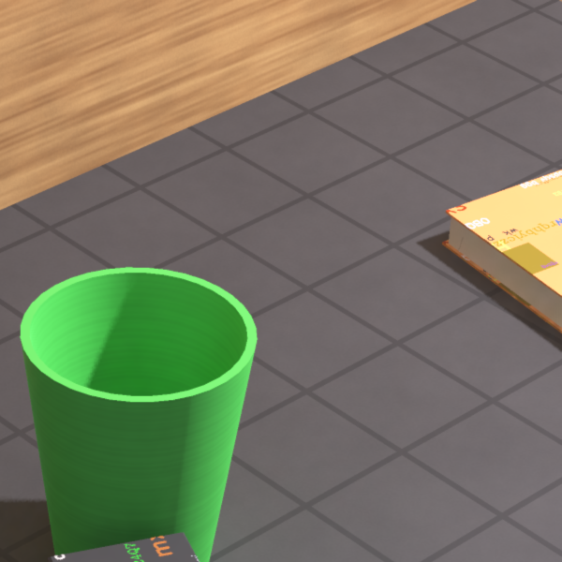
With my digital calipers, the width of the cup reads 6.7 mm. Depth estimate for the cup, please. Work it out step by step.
6.7 mm can't be right, so I'll go by the picture.
Physical size ≈ 6.7 cm
Edge pixels: (31, 405), (238, 424)
Apparent size = √((238 - 31)² + (424 - 405)²) = 208 px
Focal length ≈ 2750 px
Depth = focal length × physical size / apparent size = 2750 × 6.7 / 208 = 88.6 cm
